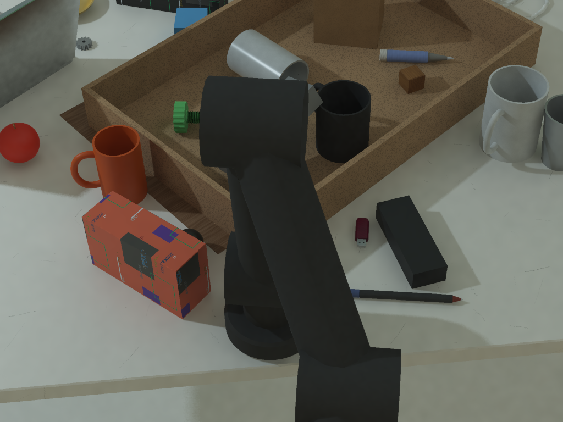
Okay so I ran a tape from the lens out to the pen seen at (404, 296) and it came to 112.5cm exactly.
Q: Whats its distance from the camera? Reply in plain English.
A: Depth: 112.5cm.
